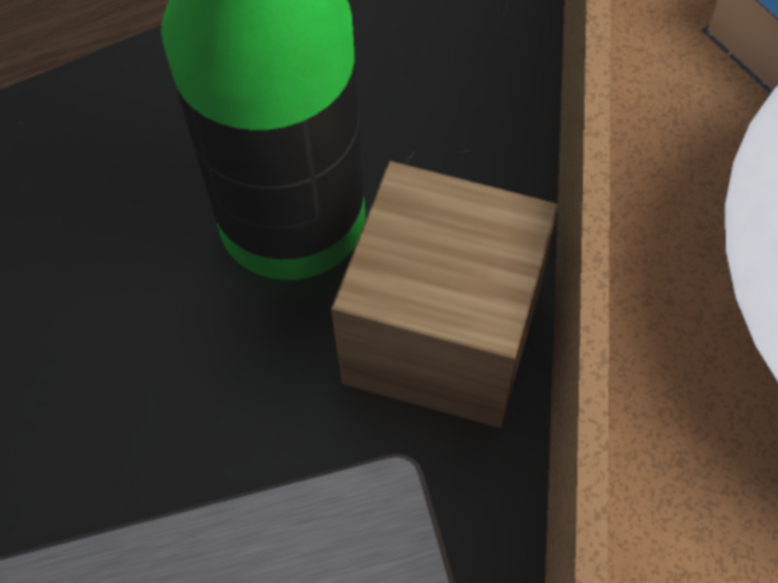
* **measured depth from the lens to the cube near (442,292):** 331 millimetres
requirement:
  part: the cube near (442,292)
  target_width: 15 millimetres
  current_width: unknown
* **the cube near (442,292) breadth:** 60 millimetres
